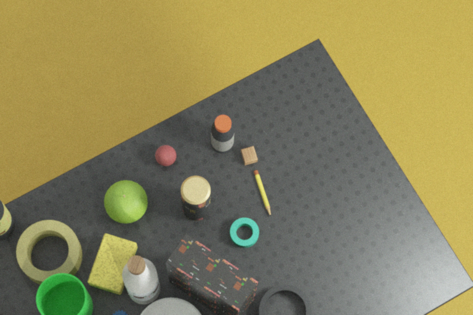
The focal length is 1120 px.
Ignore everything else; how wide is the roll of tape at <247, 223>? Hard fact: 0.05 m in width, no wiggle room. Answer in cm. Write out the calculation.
True span = 5.0 cm (your figure)
No estimate is needed, so the answer is 5.0 cm.
